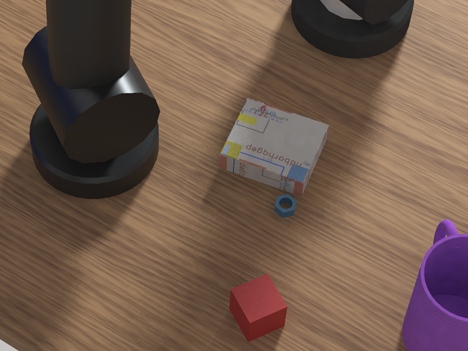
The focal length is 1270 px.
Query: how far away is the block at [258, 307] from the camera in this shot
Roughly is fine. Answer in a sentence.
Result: It's 113 cm away.
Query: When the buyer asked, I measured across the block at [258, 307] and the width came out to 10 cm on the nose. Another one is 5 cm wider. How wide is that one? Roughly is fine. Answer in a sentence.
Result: That comes to 15 cm.
